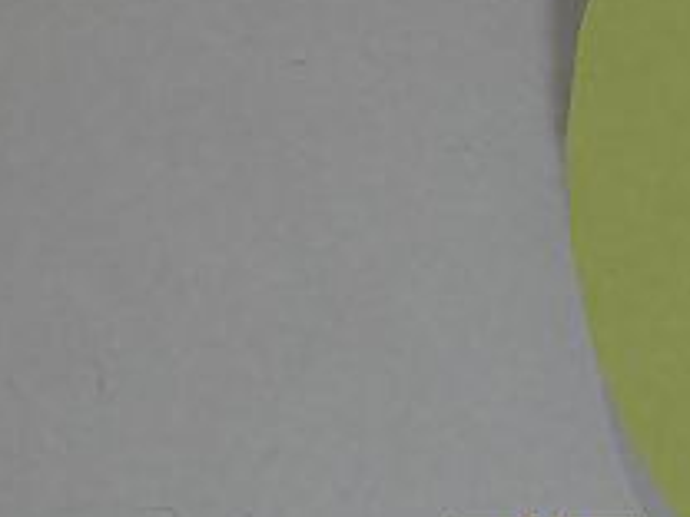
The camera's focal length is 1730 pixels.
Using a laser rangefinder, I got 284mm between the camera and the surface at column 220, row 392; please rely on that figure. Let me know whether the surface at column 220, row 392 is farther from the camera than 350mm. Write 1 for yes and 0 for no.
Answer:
0
